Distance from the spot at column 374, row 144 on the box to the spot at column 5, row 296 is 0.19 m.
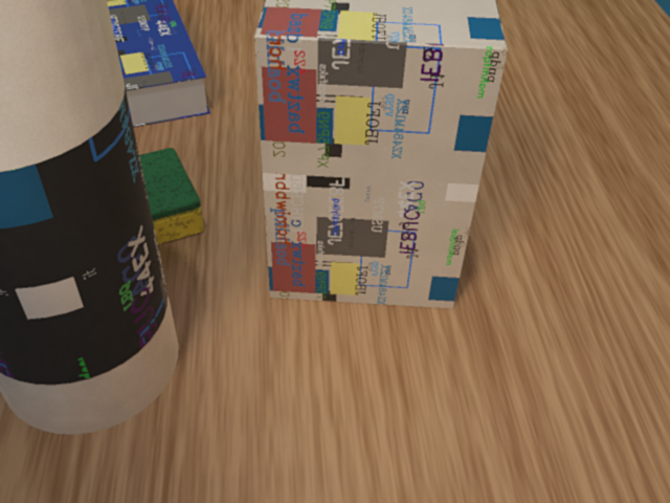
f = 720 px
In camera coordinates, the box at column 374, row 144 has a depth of 0.37 m.
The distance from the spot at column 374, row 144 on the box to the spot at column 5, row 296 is 0.19 m.
